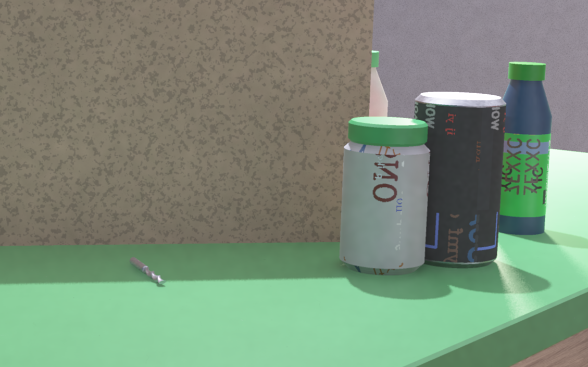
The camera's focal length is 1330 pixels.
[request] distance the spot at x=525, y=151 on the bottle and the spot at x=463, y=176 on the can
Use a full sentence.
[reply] In the real scene, the spot at x=525, y=151 on the bottle and the spot at x=463, y=176 on the can are separated by 15.7 cm, point to point.
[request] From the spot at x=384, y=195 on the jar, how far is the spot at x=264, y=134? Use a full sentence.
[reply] A string stretched from the spot at x=384, y=195 on the jar to the spot at x=264, y=134 would measure 13.8 cm.
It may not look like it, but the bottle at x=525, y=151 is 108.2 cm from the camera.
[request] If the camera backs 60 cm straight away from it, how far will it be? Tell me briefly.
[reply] That comes to 168.2 cm.
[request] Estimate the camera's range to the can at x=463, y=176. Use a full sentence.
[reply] The z-distance from the camera to the can at x=463, y=176 is 94.3 cm.
